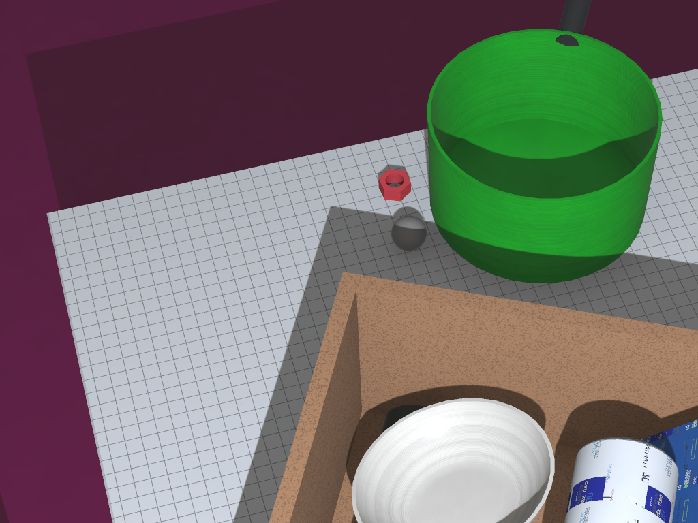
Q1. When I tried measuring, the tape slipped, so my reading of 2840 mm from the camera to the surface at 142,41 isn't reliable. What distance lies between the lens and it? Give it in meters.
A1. Approximately 3.05m.

